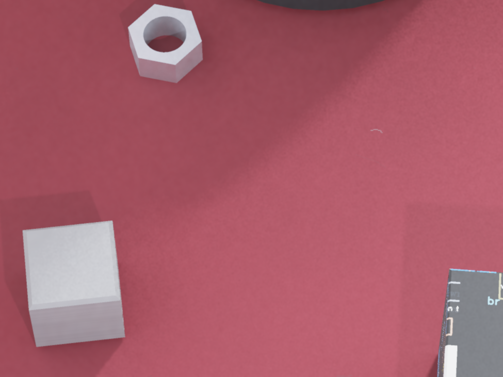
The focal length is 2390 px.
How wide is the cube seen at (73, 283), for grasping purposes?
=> Roughly 33 mm.
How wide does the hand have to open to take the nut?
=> Roughly 27 mm.
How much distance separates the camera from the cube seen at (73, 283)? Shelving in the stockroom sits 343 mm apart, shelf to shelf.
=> Roughly 855 mm.
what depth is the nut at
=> Roughly 941 mm.
